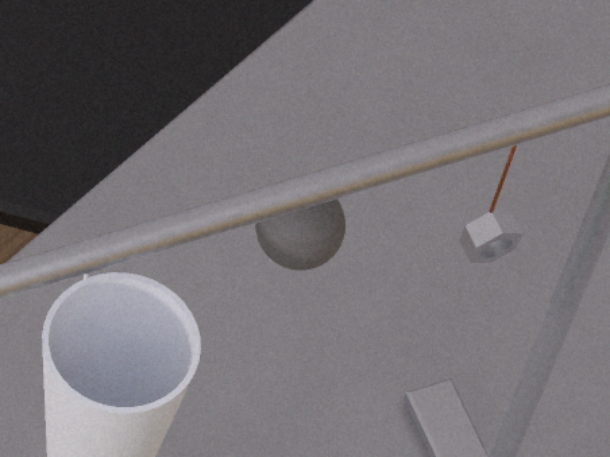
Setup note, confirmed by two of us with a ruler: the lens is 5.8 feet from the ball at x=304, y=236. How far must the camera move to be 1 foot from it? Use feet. It works out to 4.8 feet.
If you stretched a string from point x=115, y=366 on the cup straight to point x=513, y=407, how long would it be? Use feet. I get 1.2 feet.
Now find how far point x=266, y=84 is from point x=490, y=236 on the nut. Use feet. 1.7 feet
